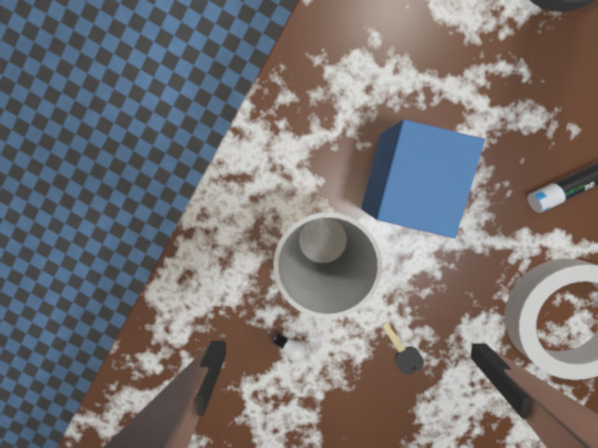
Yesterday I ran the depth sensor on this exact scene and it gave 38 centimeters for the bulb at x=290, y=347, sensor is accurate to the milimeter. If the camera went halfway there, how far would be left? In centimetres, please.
19 centimeters.

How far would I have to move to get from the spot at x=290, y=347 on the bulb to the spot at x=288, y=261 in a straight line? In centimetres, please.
~12.2 centimeters.

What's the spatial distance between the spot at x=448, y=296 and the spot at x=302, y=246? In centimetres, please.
~16.7 centimeters.

